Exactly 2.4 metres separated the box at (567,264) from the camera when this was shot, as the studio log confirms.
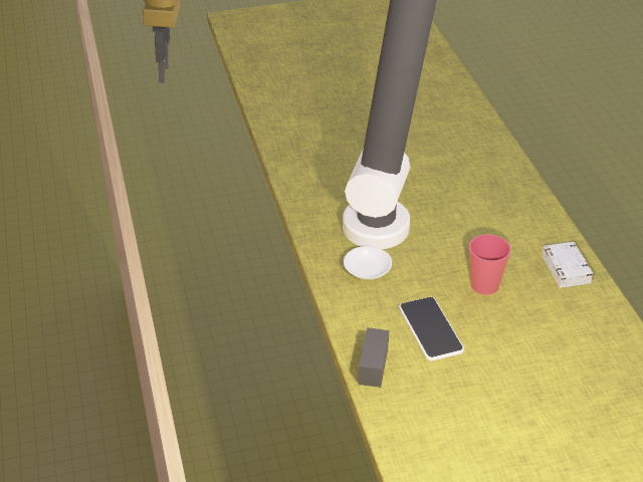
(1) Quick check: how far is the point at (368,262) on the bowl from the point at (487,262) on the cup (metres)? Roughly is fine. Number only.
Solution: 0.3
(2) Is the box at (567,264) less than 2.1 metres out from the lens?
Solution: No
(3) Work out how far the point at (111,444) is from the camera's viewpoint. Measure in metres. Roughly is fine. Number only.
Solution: 3.4
